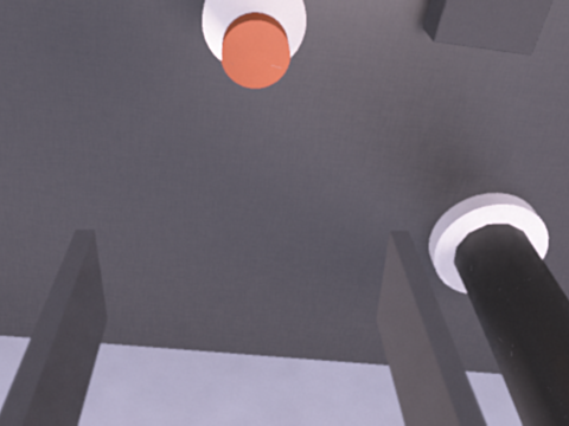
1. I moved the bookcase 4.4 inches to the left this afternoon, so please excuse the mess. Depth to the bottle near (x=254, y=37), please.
Approximately 10.4 inches
